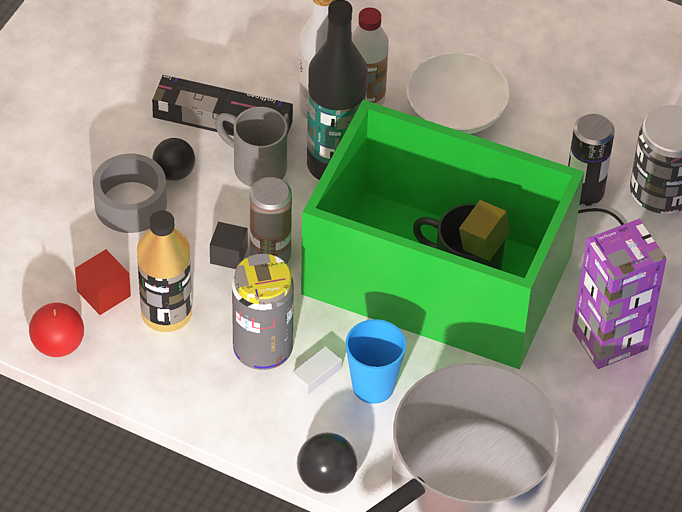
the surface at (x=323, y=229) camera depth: 3.23 m
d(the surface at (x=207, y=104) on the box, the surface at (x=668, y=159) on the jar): 0.62 m
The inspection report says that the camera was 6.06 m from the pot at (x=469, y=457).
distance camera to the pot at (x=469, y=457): 6.06 m
